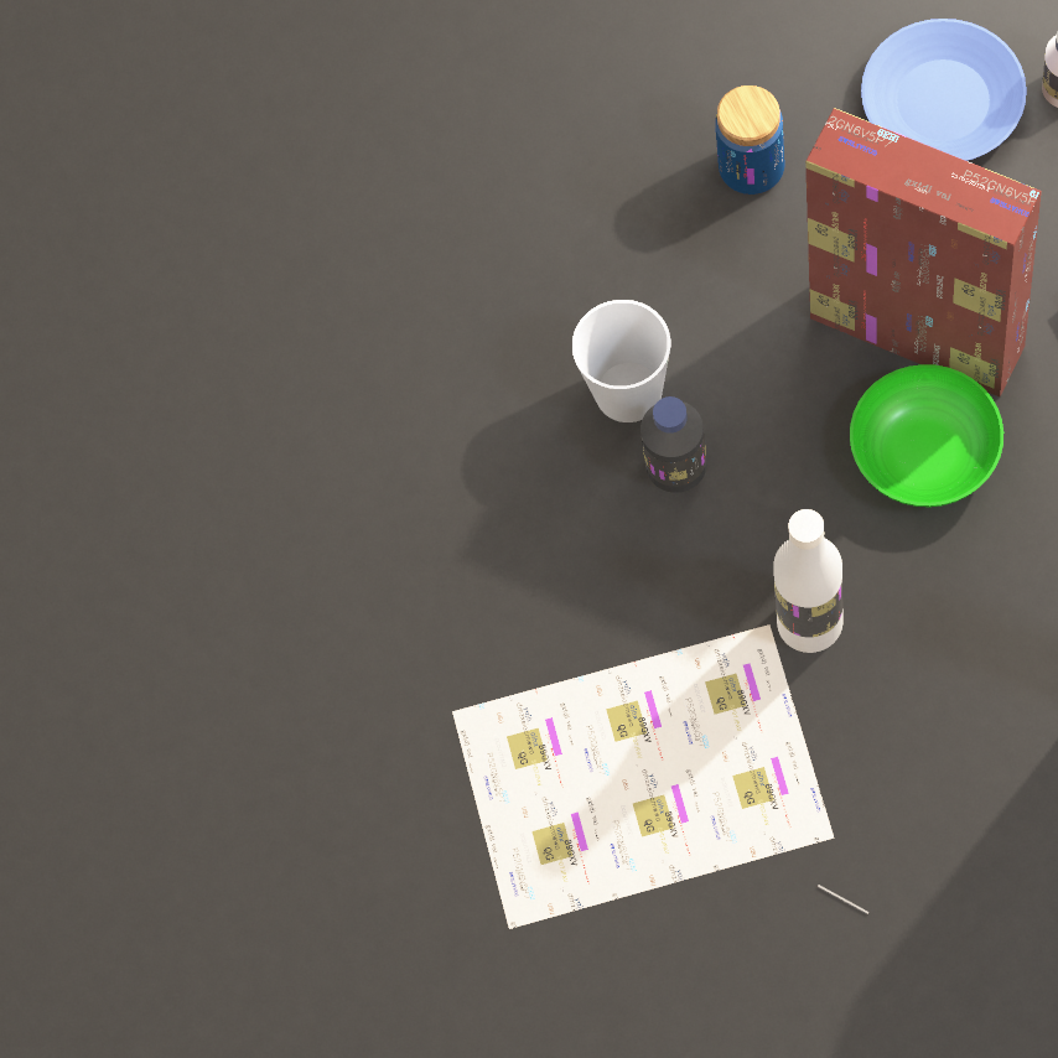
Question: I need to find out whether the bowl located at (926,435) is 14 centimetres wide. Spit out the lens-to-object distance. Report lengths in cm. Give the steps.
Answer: True span ~ 14.0 cm
Edge pixels: (850, 435), (1002, 435)
Apparent span = 1002 - 850 = 152 px
Focal length ~ 3350 px
Depth = focal length * true span / apparent span = 3350 * 14.0 / 152 = 308.6 cm
